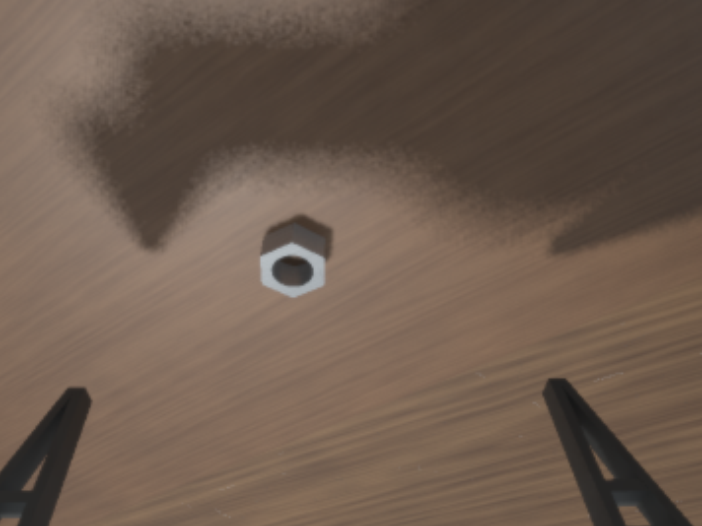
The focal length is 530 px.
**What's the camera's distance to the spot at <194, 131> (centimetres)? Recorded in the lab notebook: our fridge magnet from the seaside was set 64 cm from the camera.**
11.6

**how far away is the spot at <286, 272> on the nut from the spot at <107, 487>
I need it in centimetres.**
14.7

